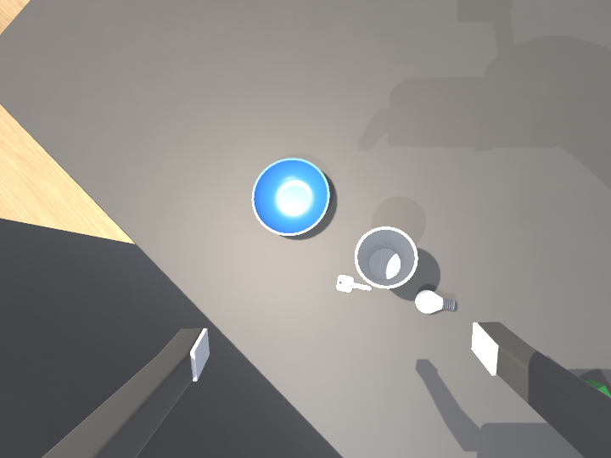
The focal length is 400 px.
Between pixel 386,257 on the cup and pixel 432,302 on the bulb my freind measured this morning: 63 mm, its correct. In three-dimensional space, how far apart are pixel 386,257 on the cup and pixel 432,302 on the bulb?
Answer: 63 mm.
